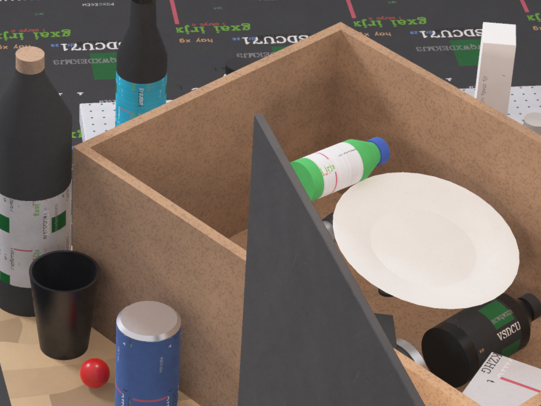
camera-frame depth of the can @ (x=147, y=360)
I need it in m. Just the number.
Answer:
2.51
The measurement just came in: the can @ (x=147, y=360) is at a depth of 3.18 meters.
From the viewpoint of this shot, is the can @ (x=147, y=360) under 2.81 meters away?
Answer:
no
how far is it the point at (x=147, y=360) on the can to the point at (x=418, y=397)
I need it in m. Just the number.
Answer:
0.8
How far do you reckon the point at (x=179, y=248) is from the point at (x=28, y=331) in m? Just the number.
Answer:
0.33
